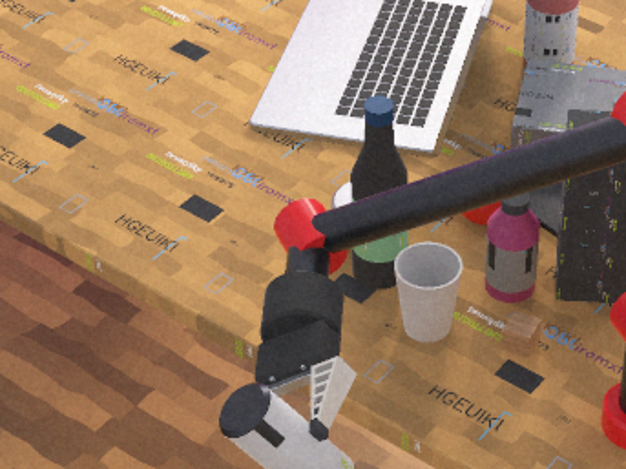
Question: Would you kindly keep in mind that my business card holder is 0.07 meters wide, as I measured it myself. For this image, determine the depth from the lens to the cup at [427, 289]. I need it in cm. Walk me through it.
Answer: Physical size ≈ 6.0 cm
Edge pixels: (398, 292), (457, 292)
Size in pixels = 457 - 398 = 59 px
Focal length ≈ 1670 px
Distance = focal length × physical size / size in pixels = 1670 × 6.0 / 59 = 169.8 cm
